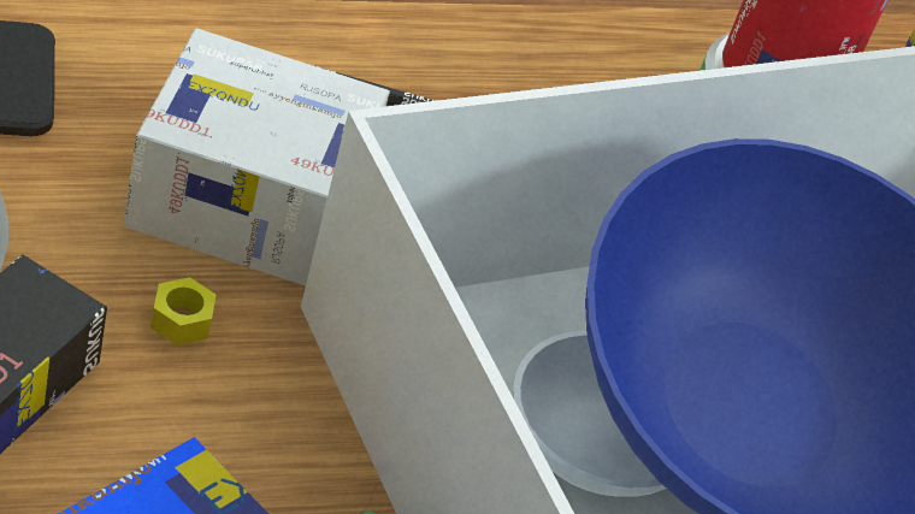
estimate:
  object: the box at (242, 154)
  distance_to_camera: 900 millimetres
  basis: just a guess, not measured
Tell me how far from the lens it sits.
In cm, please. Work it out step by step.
True size ≈ 8.7 cm
Edge pixels: (143, 121), (330, 182)
Size in pixels = sqrt((330 - 143)^2 + (182 - 121)^2) = 197 px
Focal length ≈ 1980 px
Depth = focal length * true size / size in pixels = 1980 * 8.7 / 197 = 87.4 cm
